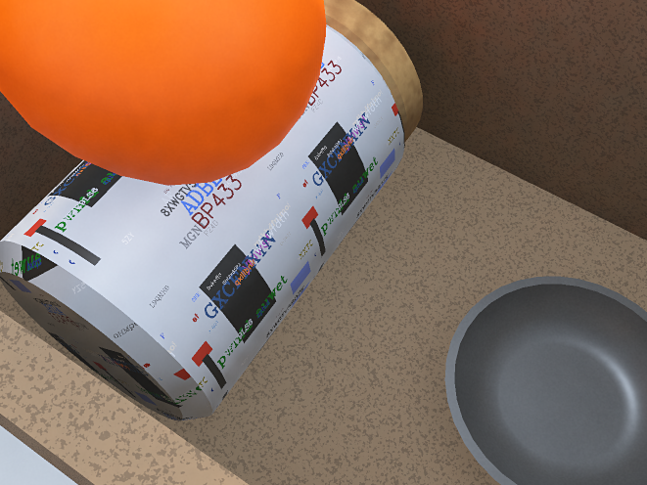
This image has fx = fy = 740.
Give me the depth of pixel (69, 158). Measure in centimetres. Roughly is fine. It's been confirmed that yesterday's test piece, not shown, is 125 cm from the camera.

29 cm

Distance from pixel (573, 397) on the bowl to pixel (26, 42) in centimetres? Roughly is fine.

20 cm

